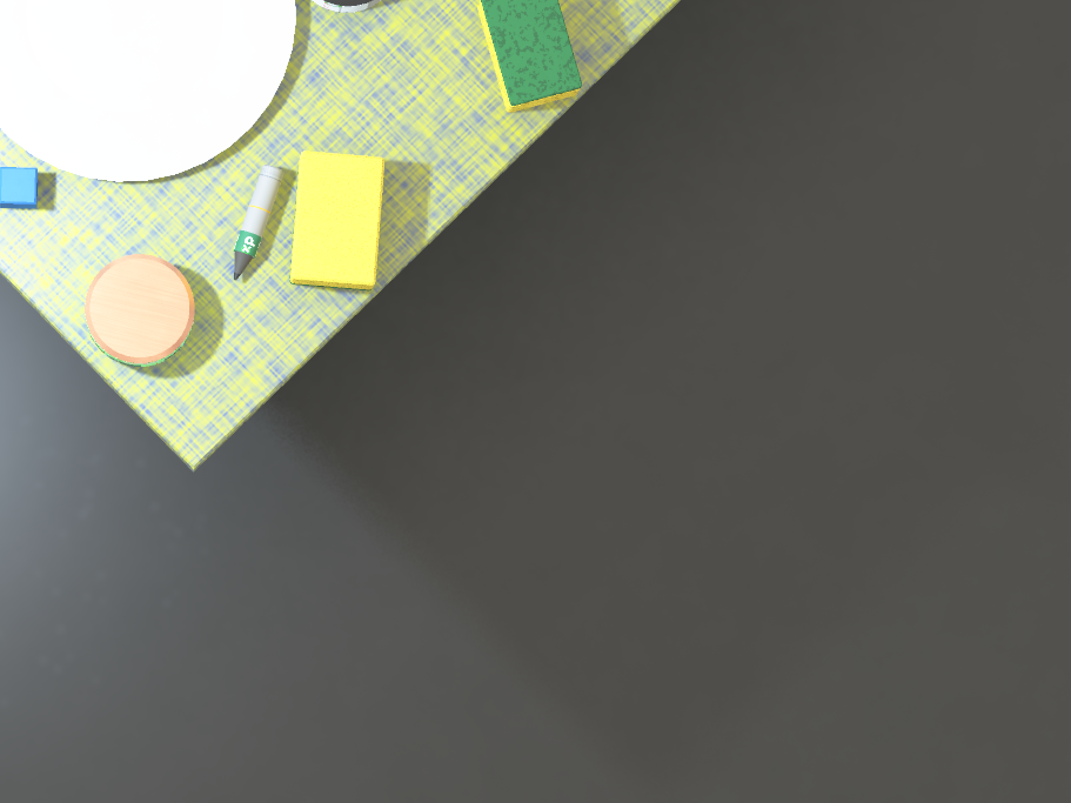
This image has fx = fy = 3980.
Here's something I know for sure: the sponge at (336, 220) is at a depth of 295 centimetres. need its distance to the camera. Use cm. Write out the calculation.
Distance from the camera = 295.0 cm (from the question)
Answer: 295.0 cm
